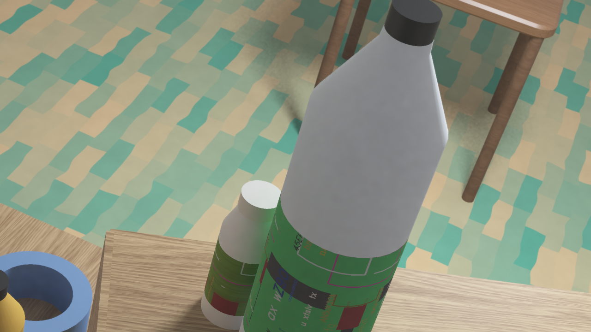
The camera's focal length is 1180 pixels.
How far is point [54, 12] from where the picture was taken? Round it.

About 277 cm.

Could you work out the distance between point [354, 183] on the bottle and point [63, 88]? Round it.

About 193 cm.

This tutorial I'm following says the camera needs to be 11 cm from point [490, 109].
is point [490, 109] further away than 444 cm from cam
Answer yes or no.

No.

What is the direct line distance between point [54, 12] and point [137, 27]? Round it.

About 20 cm.

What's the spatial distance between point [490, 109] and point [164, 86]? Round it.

About 80 cm.

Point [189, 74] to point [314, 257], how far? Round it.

About 200 cm.

